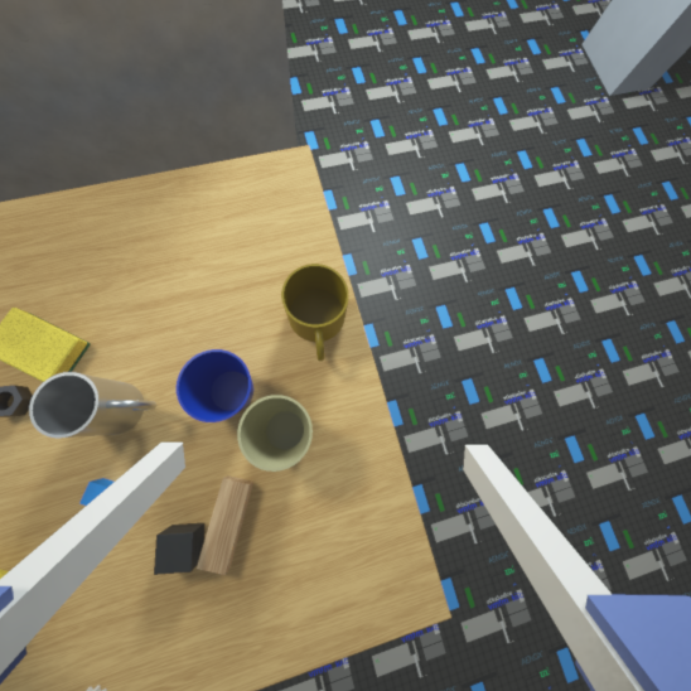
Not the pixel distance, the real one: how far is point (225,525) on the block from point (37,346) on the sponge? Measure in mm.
341
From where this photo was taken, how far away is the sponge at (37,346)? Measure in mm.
436
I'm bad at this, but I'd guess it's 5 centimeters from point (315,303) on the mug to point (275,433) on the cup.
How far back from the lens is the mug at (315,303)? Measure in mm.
498
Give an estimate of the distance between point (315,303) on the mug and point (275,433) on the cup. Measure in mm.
196
